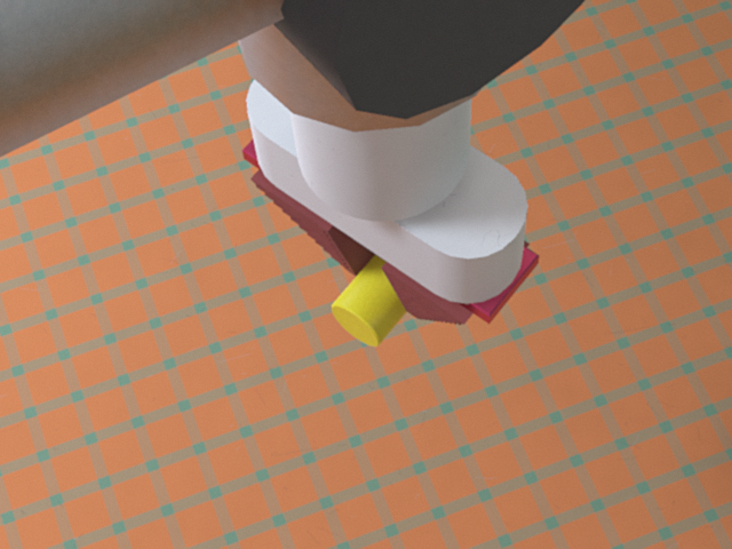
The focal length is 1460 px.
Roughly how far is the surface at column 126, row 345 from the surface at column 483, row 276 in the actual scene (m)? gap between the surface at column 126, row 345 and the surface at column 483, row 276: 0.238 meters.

0.238

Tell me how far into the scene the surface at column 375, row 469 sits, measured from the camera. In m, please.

0.501

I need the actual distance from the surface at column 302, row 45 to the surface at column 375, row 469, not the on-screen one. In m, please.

0.306

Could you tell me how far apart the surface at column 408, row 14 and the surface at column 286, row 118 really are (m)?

0.121

